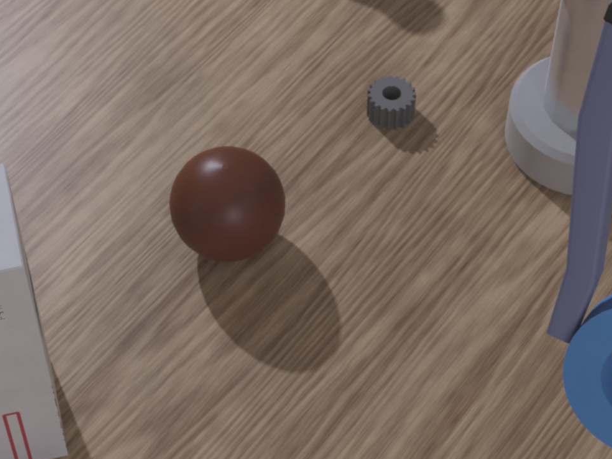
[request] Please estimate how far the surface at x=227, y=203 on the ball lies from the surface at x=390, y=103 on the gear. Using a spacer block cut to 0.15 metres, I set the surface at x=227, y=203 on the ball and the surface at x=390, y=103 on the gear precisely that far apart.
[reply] 0.15 metres
